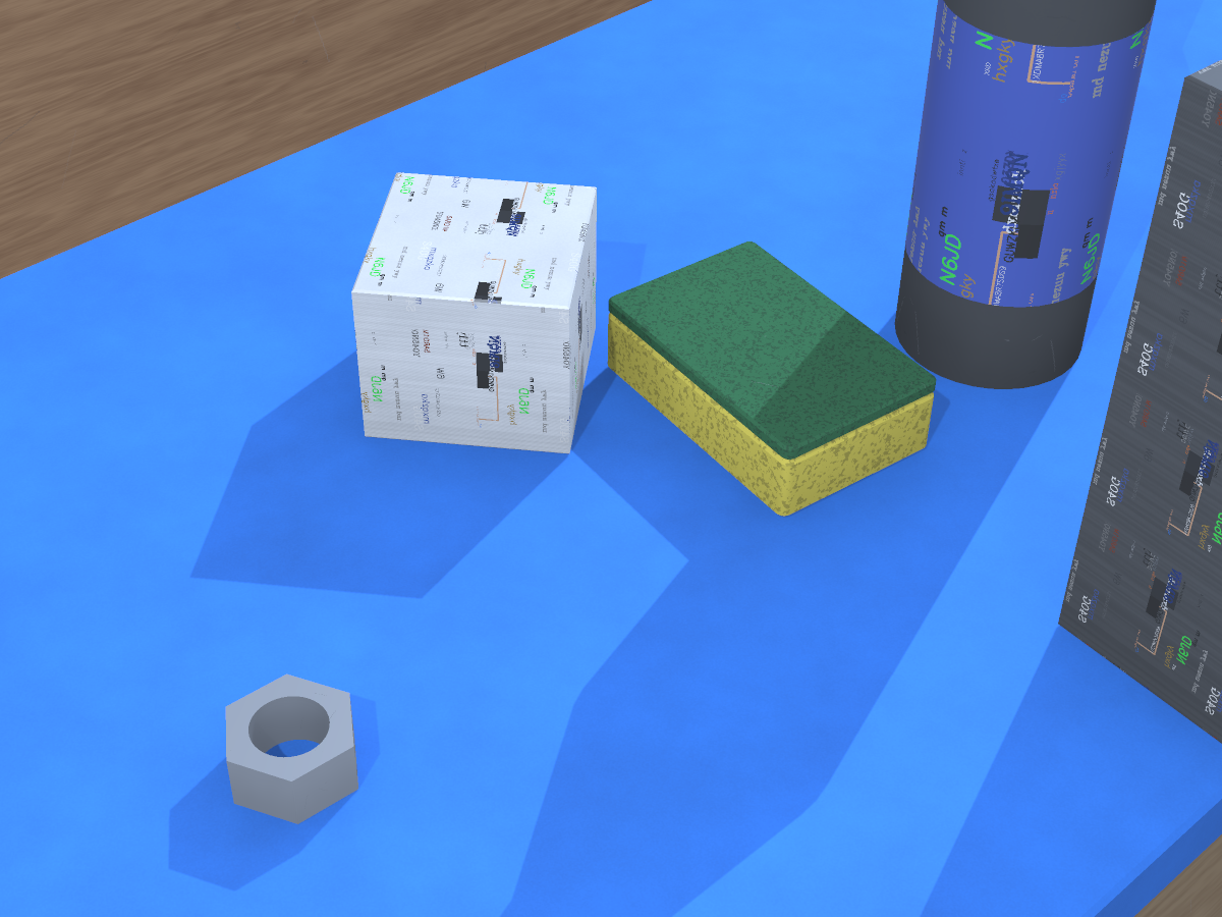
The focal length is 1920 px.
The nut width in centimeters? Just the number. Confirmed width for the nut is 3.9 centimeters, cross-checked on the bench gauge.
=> 3.9
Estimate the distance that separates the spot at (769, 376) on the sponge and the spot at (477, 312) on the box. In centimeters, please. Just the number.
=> 11.1
